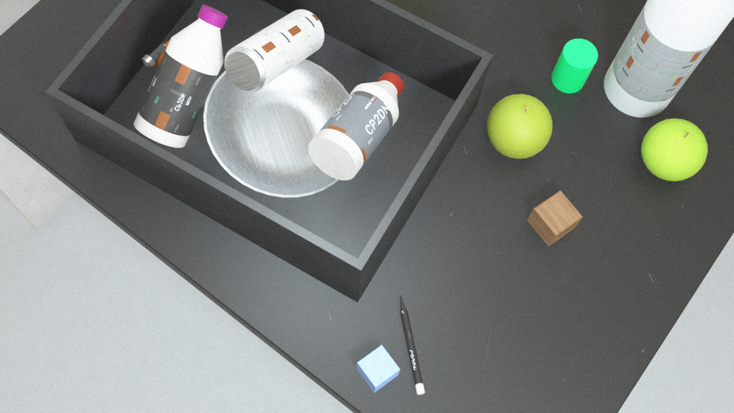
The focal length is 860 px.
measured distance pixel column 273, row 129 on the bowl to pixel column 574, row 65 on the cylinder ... 37.4 centimeters
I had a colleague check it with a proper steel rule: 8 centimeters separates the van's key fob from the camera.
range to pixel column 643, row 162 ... 107.7 centimeters
